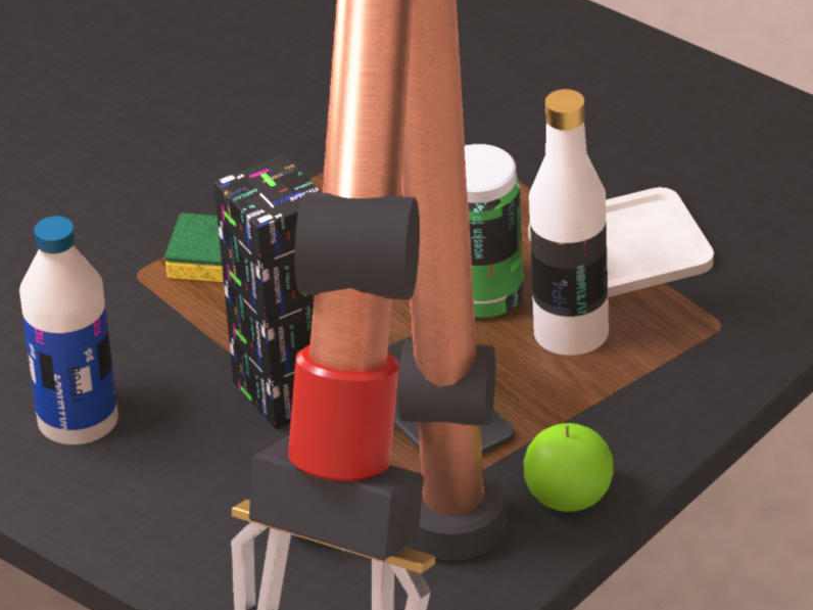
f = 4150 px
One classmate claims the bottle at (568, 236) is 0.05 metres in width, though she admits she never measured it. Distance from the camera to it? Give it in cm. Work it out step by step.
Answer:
Actual size ≈ 6.0 cm
Edges: (530, 223), (606, 221)
Size in pixels = √((606 − 530)² + (223 − 221)²) = 76 px
Distance = focal length × actual size / size in pixels = 4150 × 6.0 / 76 = 327.6 cm
